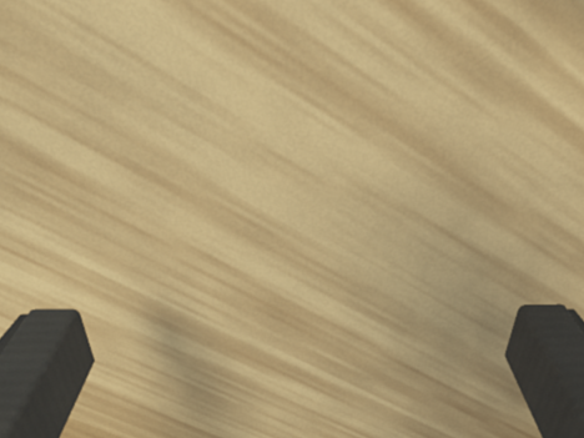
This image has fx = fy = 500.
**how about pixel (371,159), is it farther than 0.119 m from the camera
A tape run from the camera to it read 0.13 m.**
yes

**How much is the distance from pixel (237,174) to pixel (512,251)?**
I get 0.082 m.

